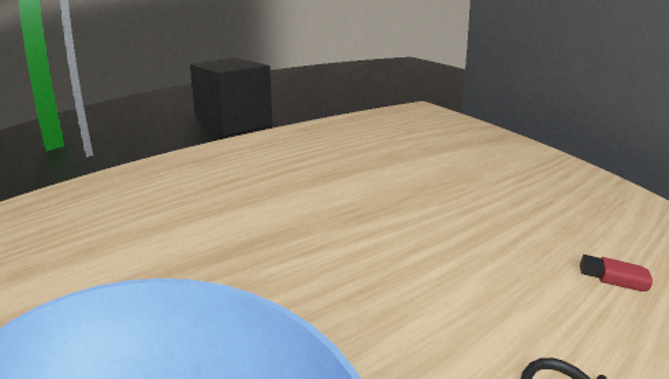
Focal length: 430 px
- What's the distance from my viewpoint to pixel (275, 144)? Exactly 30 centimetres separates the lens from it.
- 30 centimetres
